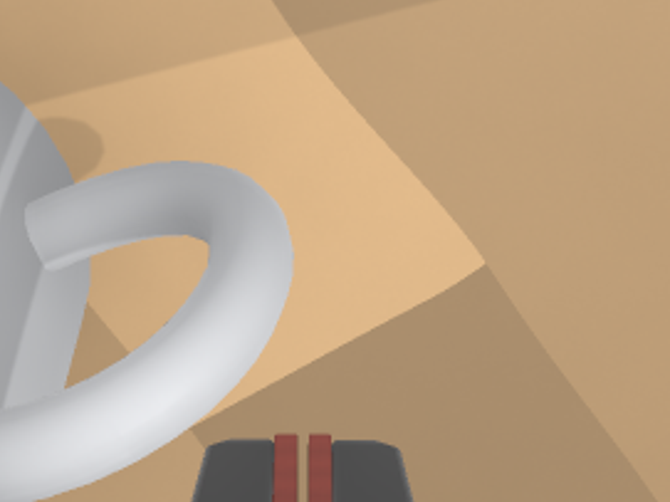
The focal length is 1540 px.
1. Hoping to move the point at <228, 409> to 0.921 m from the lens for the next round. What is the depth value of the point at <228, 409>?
0.251 m.
